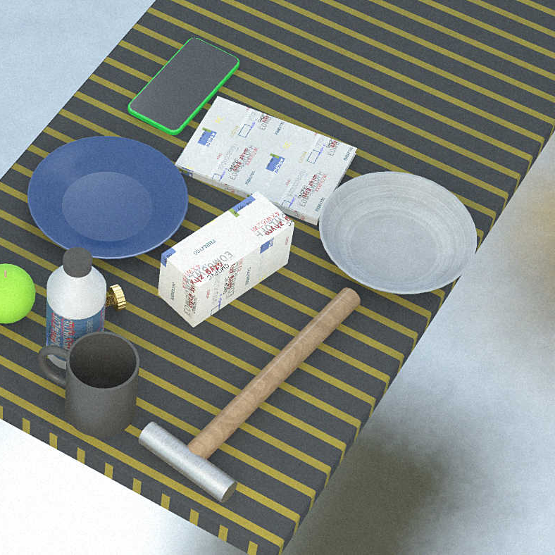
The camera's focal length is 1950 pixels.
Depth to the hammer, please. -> 2.04 meters.
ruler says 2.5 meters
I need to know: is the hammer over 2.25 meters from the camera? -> Yes.
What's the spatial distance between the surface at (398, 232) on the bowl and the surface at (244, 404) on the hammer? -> 0.39 meters.
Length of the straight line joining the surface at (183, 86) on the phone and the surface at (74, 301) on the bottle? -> 0.54 meters.
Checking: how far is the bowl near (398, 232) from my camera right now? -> 2.71 meters.
